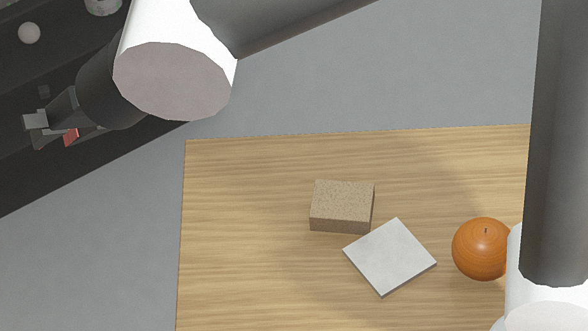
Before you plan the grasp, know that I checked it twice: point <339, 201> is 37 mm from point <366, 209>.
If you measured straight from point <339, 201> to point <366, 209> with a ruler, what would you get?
Based on your figure, 37 mm.
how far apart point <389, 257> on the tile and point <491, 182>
184 mm
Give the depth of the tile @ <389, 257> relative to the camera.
The depth is 1657 mm.
